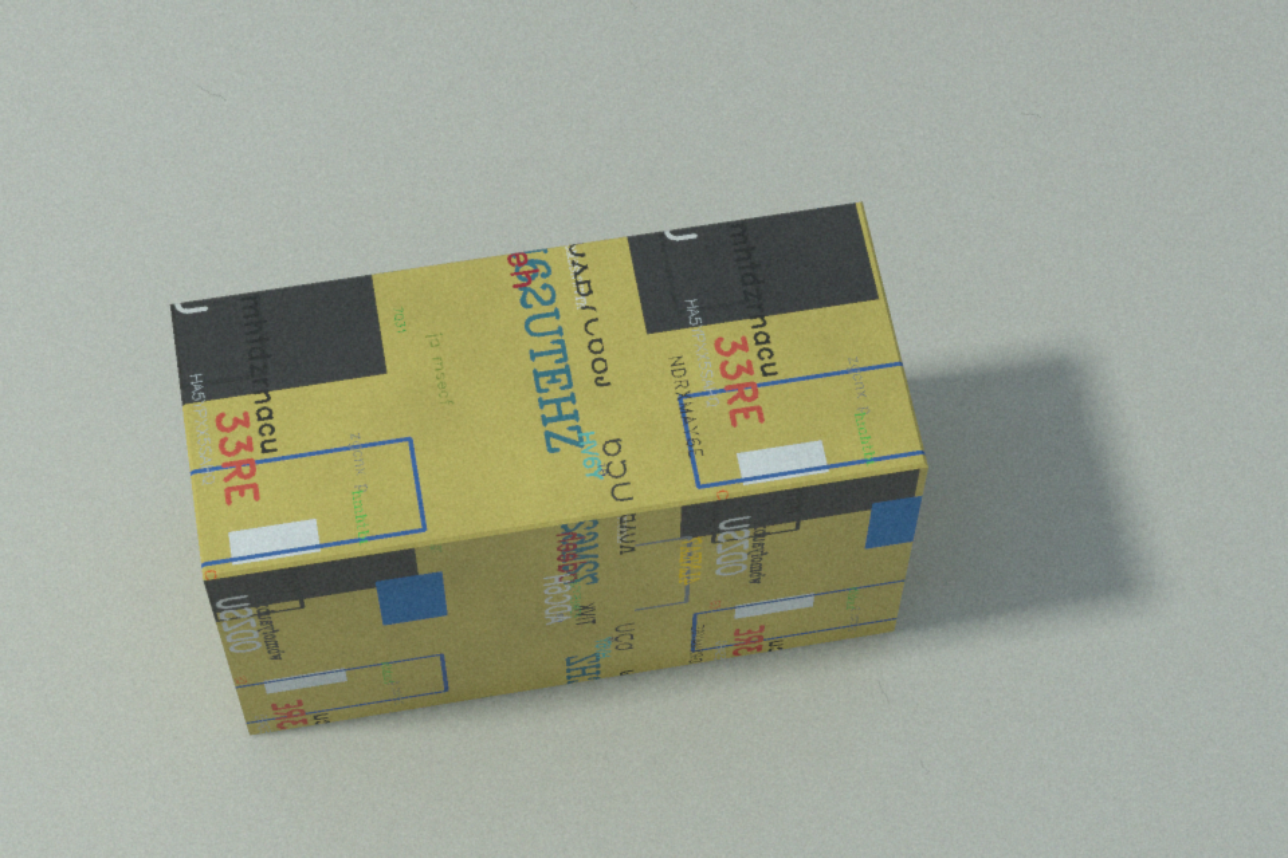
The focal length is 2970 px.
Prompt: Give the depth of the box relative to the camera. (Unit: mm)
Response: 635

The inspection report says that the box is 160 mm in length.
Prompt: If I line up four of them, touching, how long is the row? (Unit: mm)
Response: 640

